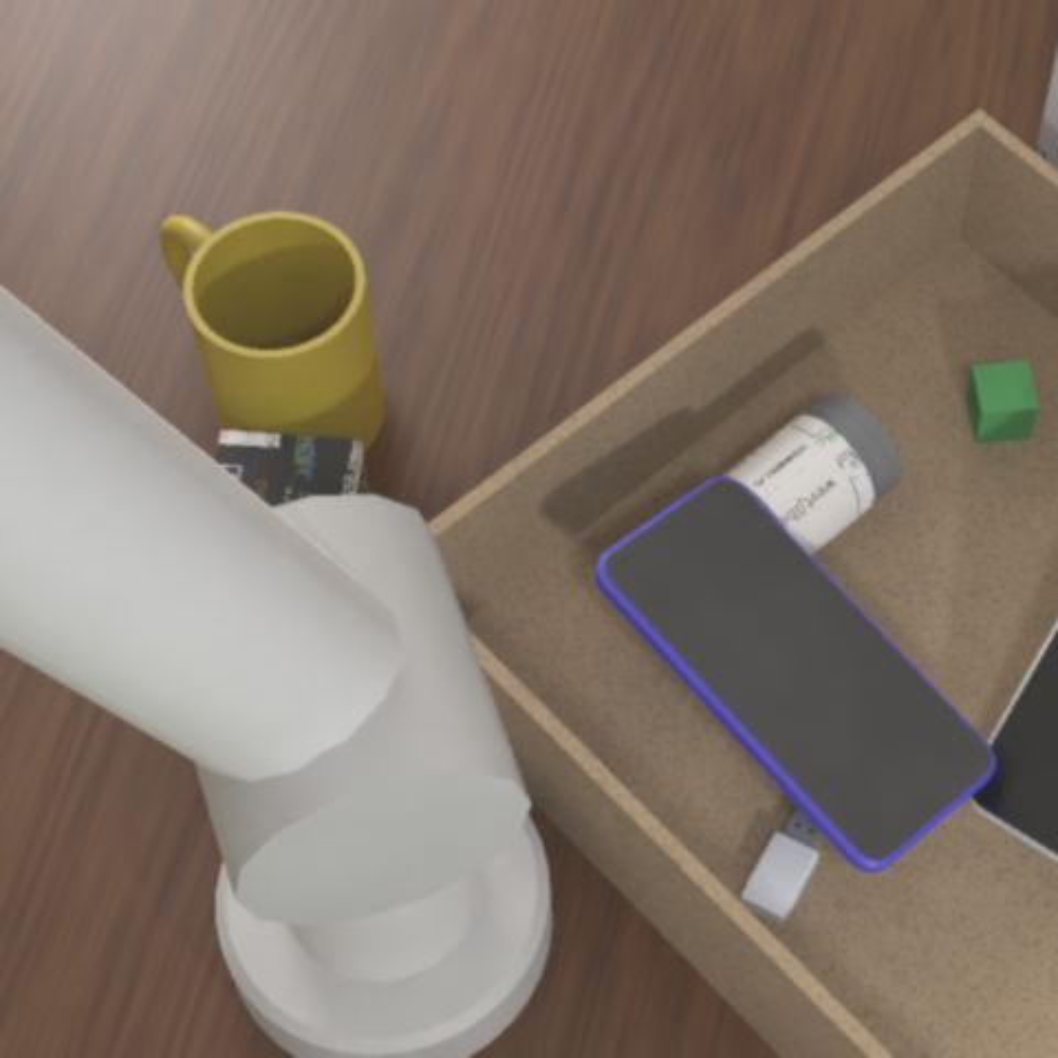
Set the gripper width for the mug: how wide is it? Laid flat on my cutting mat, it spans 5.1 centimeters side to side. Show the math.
Physical size = 5.1 cm (given)
So the width is 5.1 cm.
